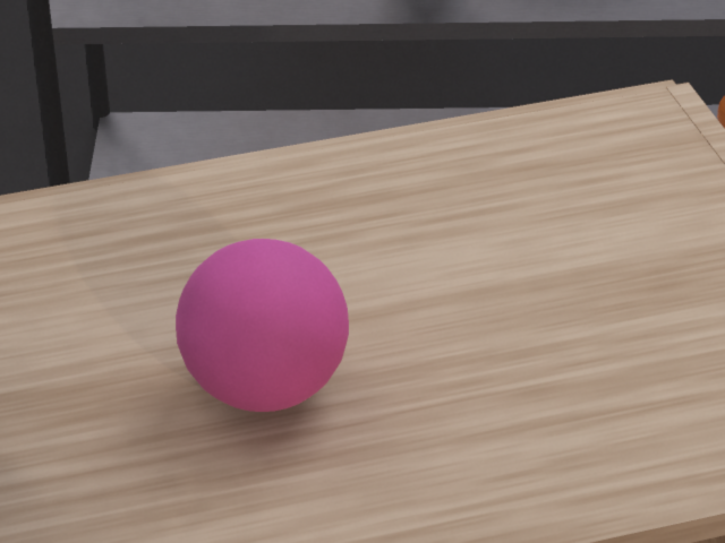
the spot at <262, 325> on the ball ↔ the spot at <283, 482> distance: 0.04 m
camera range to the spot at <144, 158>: 2.32 m
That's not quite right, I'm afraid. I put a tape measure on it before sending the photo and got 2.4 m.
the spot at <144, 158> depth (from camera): 2.4 m
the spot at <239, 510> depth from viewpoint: 0.5 m
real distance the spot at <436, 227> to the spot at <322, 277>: 0.08 m
